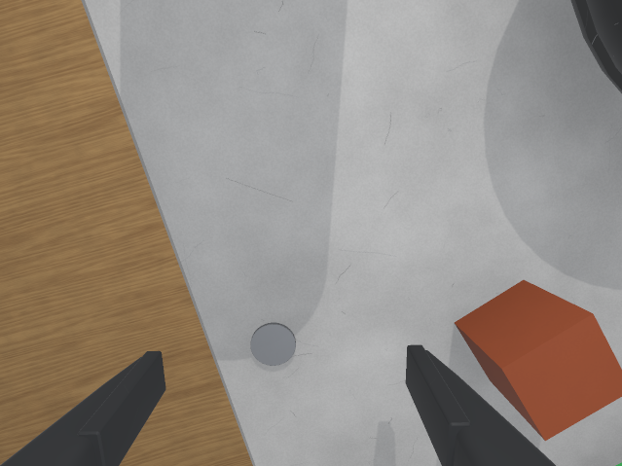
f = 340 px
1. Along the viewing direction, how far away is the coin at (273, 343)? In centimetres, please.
14.9
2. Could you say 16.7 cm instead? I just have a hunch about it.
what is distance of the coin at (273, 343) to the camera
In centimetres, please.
14.9
